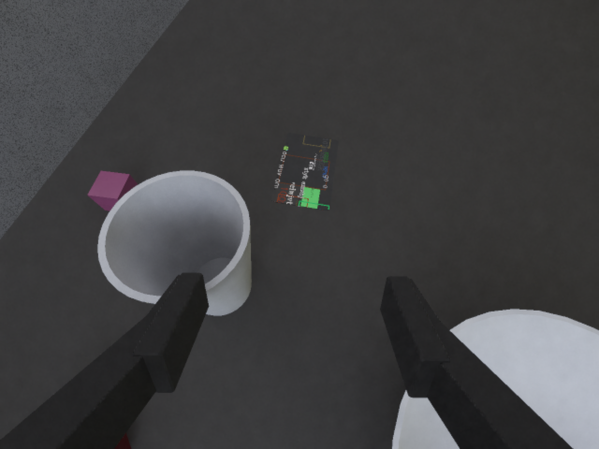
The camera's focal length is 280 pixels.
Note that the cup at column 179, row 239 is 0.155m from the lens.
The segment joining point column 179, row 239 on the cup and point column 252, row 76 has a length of 0.209m.
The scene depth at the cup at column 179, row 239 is 0.155m.
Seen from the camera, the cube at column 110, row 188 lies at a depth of 0.192m.
